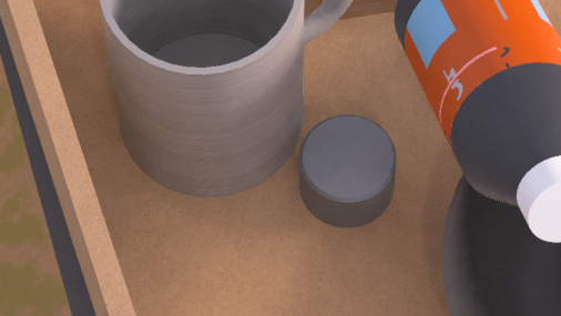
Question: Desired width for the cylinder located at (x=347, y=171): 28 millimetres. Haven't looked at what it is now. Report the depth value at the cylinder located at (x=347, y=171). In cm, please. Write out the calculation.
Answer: Physical size ~ 3.9 cm
Endpoints: (299, 171), (395, 171)
Size in pixels = 395 - 299 = 96 px
Focal length ~ 2300 px
Depth = focal length * physical size / size in pixels = 2300 * 3.9 / 96 = 93.4 cm
